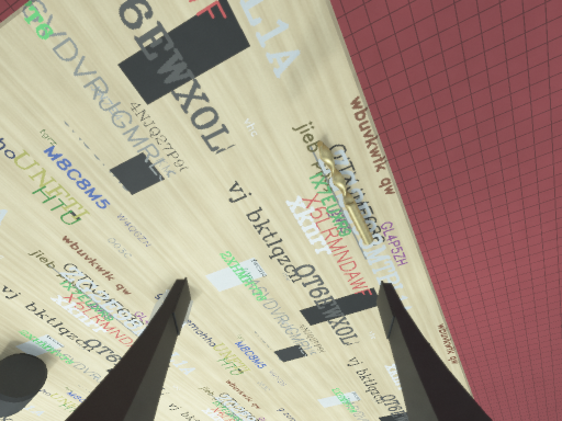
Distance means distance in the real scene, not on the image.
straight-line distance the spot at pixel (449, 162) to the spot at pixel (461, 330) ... 901 millimetres
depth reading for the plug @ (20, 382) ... 292 millimetres
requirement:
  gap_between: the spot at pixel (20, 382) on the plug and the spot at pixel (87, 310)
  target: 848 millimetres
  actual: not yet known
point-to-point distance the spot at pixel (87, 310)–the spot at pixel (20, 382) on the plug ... 98 millimetres
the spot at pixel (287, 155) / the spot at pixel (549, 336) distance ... 1929 millimetres
